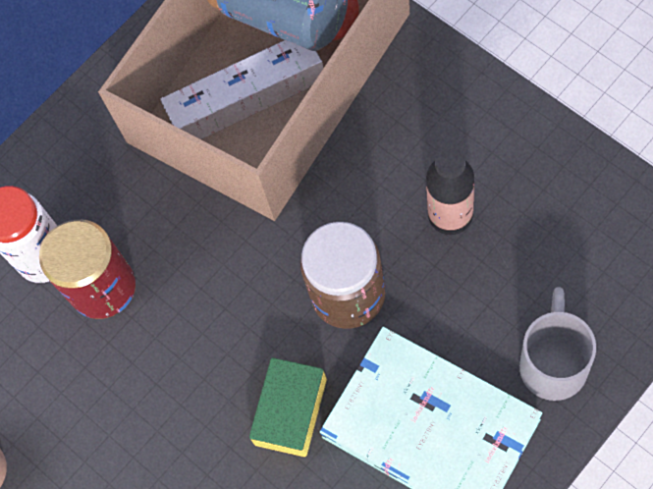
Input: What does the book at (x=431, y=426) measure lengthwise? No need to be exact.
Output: 0.19 meters
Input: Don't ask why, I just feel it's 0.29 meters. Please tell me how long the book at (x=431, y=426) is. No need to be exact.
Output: 0.19 meters
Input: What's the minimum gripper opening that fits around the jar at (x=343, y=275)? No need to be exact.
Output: 0.08 meters
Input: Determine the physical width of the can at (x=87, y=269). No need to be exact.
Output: 0.07 meters
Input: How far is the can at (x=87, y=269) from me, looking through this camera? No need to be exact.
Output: 1.22 meters
